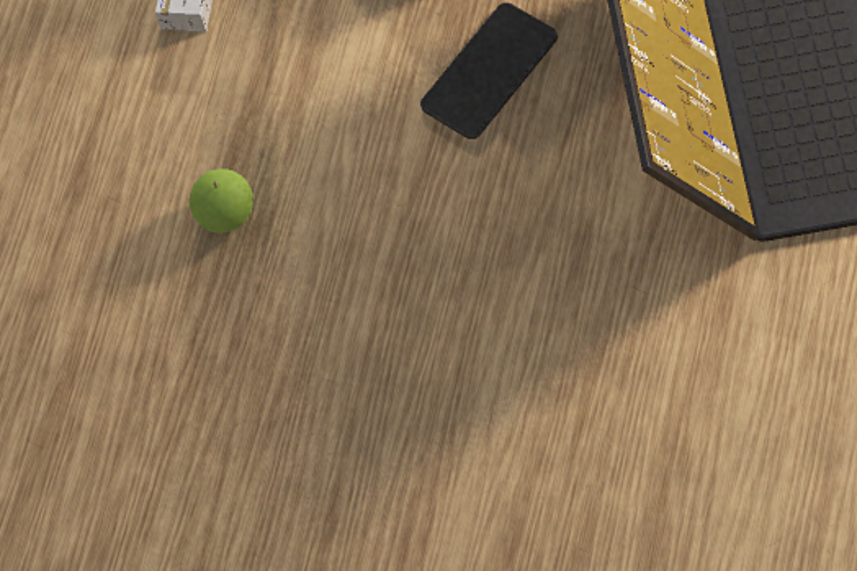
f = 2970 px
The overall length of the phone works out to 0.14 m.
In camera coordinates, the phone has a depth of 2.88 m.
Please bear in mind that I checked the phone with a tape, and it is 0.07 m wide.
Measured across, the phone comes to 0.07 m.
